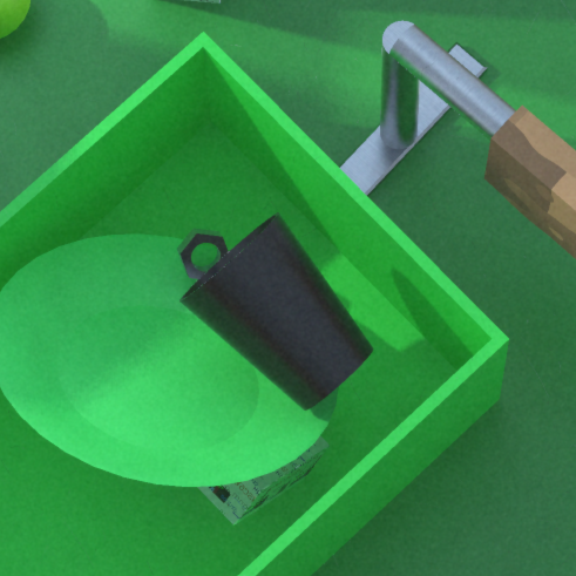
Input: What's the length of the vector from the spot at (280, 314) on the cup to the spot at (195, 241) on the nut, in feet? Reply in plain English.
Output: ~0.5 ft
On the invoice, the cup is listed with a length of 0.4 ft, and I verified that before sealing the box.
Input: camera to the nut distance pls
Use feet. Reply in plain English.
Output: The depth is 9.1 ft.
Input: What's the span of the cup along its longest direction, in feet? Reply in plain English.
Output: It's 0.4 ft long.
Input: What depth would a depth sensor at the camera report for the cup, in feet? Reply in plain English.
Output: That's 8.7 ft.
